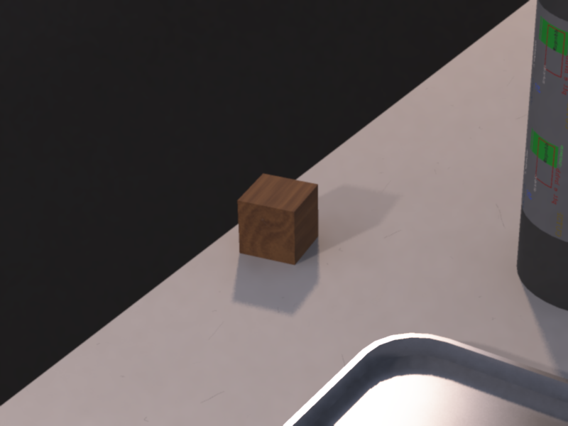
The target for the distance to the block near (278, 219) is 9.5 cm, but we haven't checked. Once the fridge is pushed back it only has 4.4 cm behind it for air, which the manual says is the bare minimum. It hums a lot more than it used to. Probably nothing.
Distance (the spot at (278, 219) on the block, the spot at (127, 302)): 41.4 cm.
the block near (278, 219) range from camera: 76 cm.
